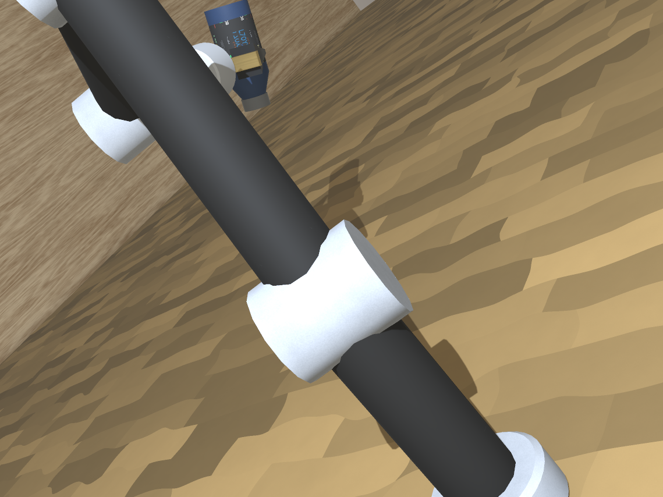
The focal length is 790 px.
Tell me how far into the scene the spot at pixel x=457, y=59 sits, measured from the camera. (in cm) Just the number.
179.3
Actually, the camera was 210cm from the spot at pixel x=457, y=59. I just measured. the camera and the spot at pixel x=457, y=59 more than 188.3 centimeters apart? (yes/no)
Yes
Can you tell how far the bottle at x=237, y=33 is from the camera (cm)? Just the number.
96.6
